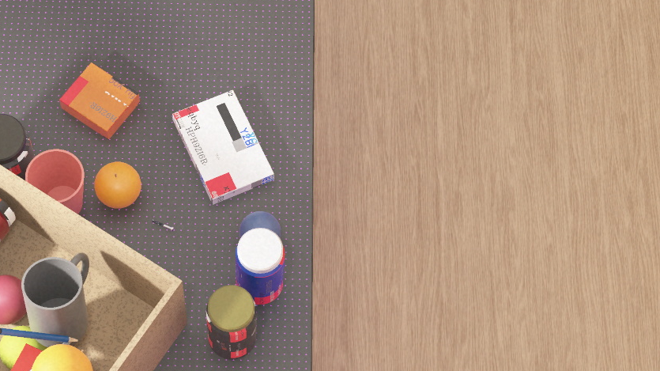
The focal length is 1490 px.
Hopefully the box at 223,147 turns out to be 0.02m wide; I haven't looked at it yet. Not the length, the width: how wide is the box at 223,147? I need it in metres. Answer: 0.1m.
